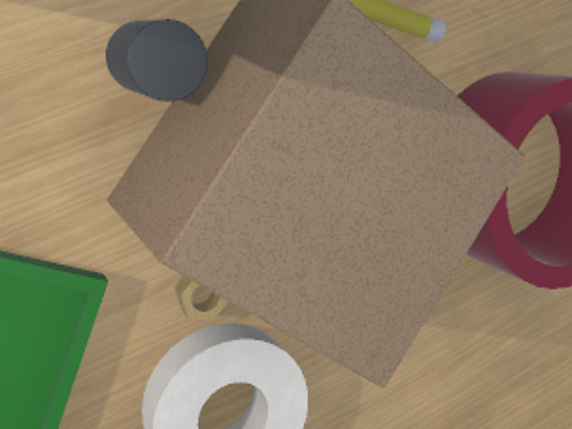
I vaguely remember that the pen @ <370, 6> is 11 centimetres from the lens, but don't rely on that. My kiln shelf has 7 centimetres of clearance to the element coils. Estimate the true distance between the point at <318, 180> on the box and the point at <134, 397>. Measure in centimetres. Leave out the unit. 14.6
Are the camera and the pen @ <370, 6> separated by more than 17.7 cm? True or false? true
